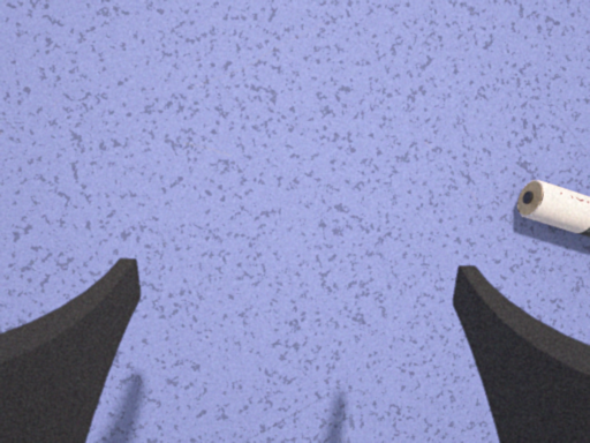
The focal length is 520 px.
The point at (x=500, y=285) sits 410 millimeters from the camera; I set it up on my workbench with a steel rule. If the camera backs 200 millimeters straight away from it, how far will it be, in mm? 610 millimeters.
